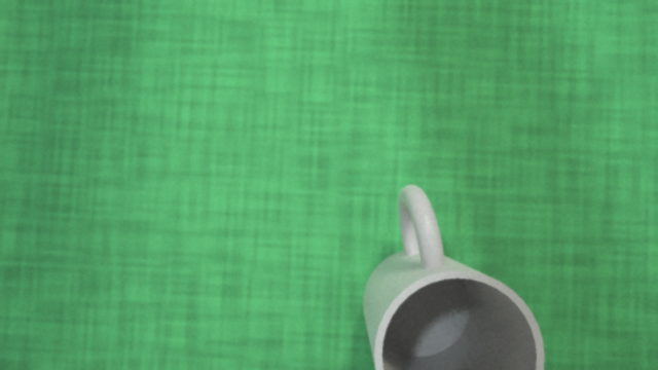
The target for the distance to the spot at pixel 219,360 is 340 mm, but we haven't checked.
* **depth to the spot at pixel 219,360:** 291 mm
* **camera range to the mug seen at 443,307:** 285 mm
